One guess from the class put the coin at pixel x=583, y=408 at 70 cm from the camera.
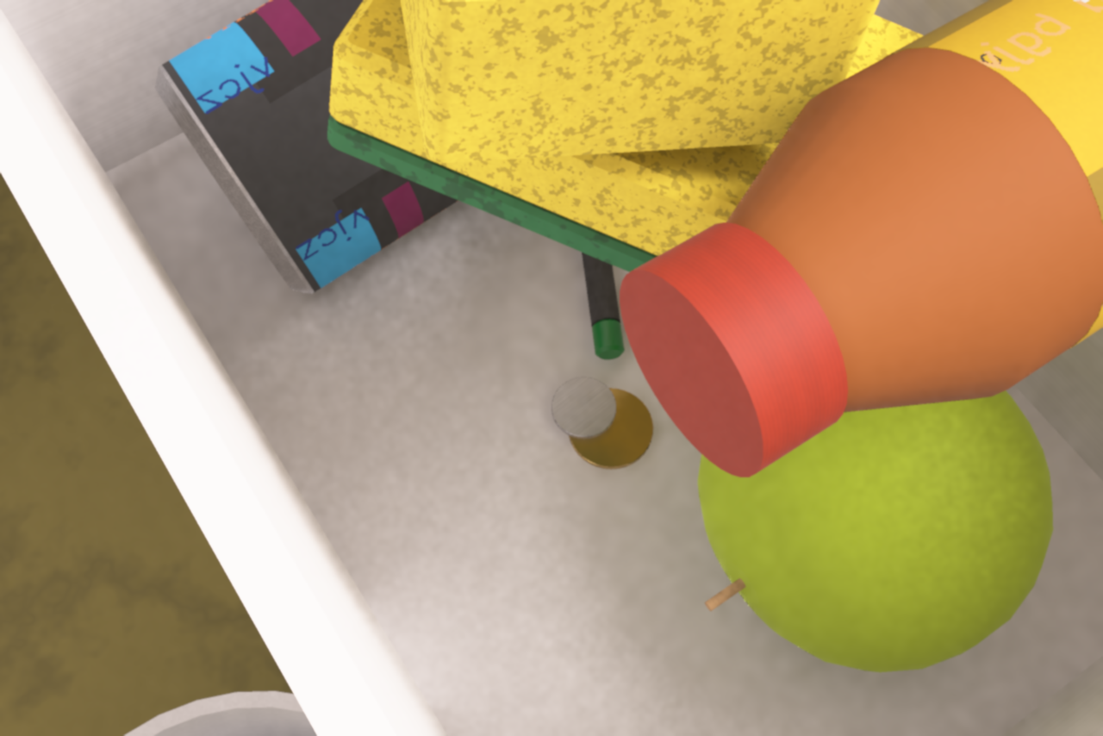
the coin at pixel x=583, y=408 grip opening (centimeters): 1.8
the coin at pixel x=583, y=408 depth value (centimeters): 32.8
